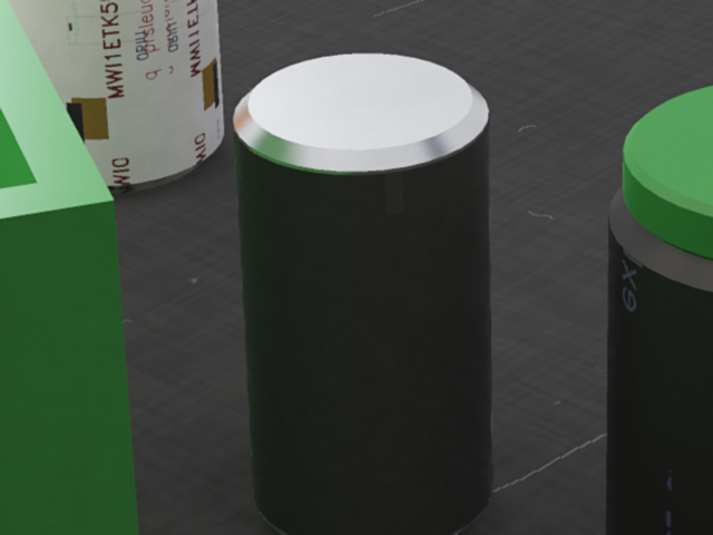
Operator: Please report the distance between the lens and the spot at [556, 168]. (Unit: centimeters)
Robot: It's roughly 104.7 cm from the lens.
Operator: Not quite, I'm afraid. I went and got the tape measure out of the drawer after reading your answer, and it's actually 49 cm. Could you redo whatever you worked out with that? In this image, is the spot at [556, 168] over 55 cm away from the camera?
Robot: No
